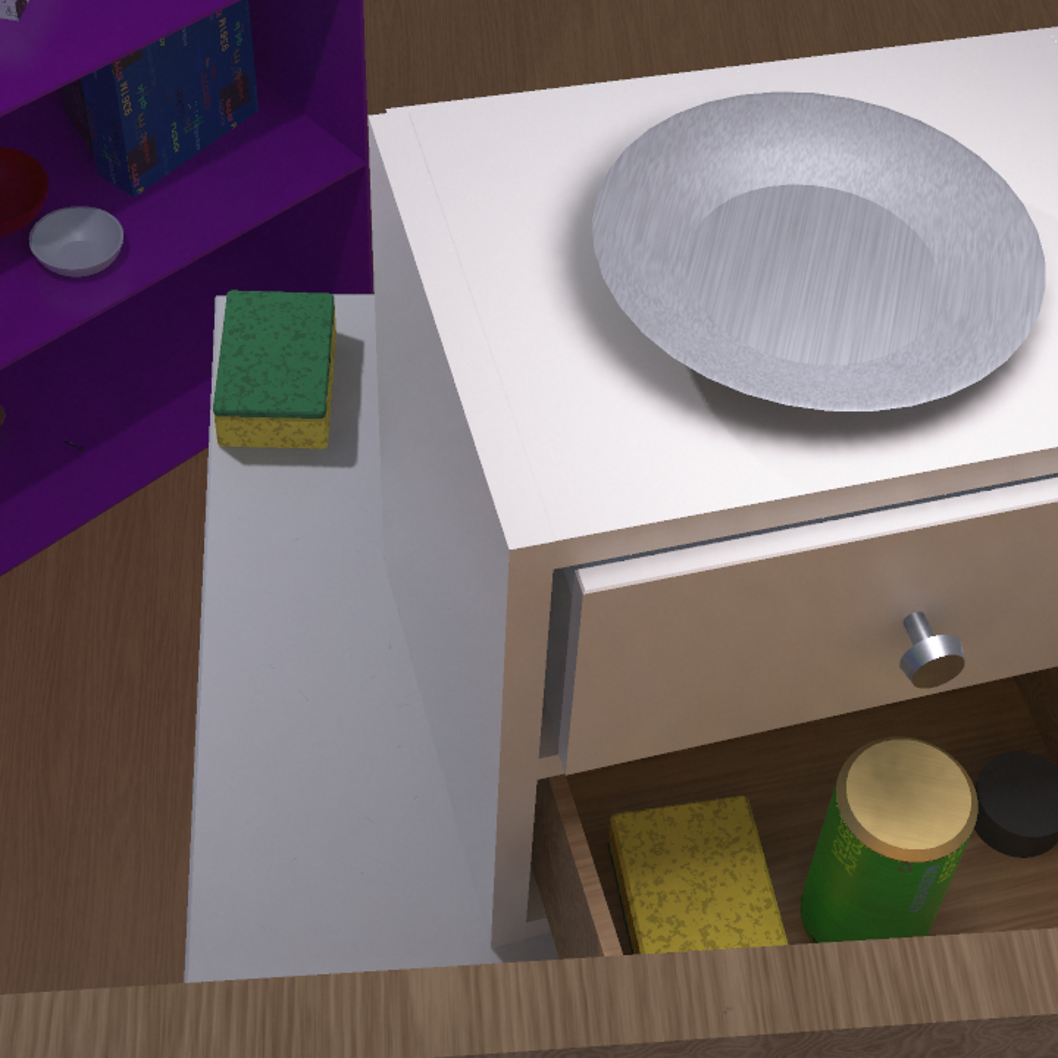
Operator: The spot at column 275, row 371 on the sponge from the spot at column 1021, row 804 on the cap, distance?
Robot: 19.7 in
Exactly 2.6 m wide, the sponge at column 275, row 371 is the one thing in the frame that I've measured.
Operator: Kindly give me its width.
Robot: I think there's been a mix-up: it looks like 2.6 in, not 2.6 m.
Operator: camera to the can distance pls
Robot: 34.5 in
